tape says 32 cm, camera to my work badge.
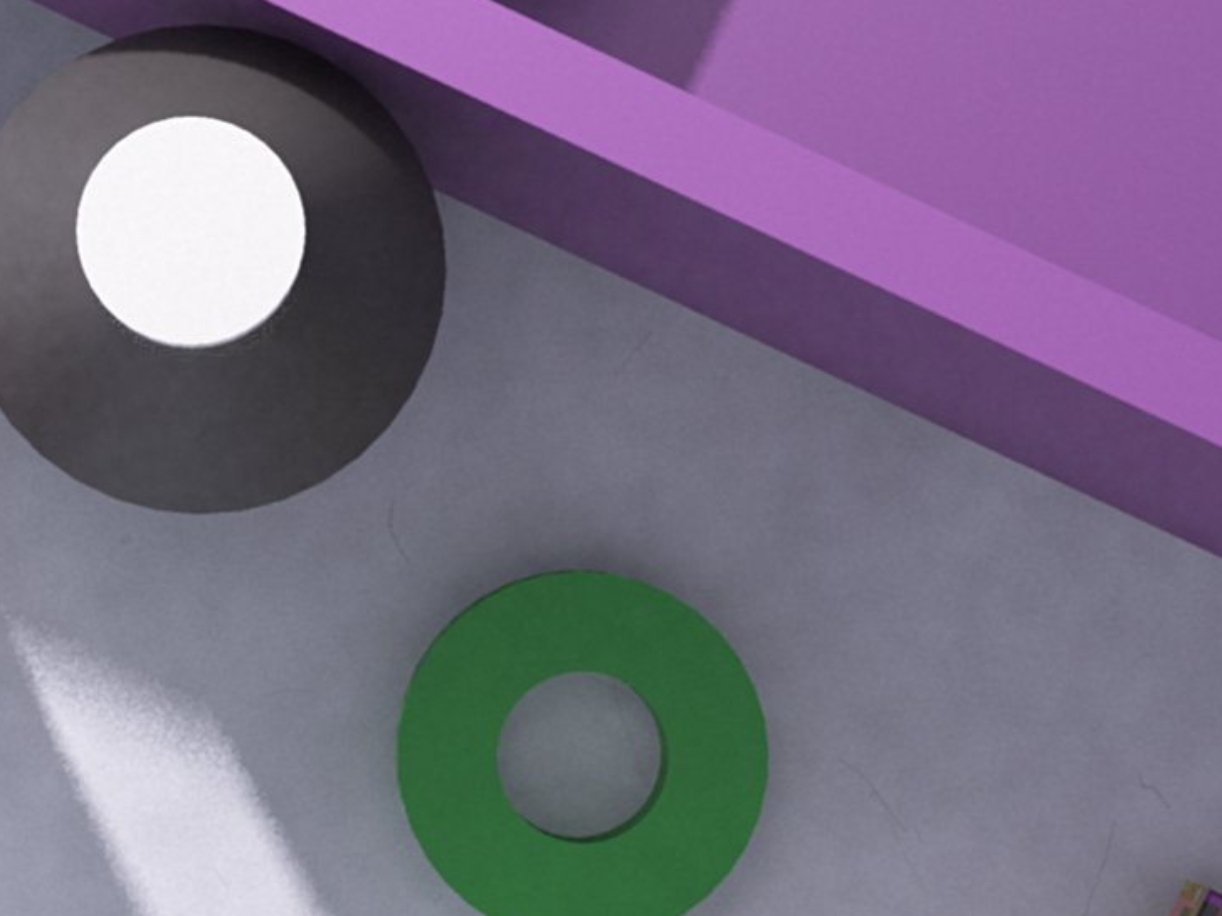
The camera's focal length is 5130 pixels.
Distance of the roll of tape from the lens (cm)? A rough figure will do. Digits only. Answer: 96
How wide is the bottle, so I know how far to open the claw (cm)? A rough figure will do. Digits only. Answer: 7
